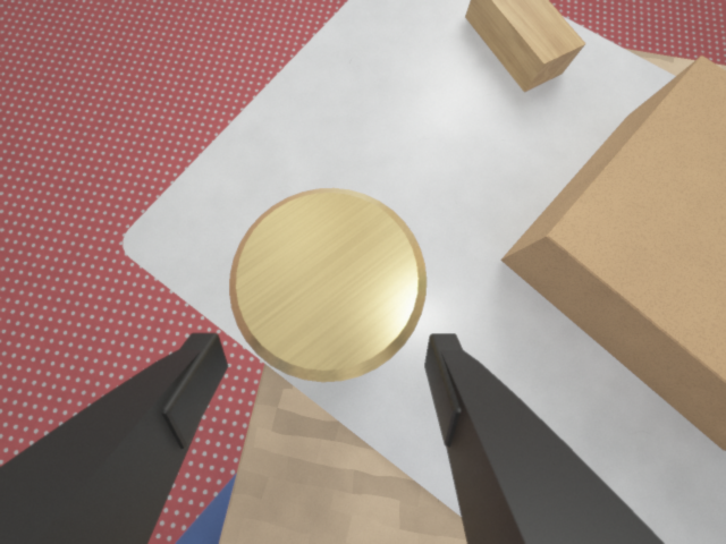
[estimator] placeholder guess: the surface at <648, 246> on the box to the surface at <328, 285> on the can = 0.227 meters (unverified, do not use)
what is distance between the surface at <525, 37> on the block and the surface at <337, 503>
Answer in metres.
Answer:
0.379 meters
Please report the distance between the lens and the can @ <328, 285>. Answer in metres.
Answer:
0.09 meters
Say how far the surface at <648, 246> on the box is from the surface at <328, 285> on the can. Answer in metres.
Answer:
0.193 meters
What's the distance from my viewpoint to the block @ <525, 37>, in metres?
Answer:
0.232 meters
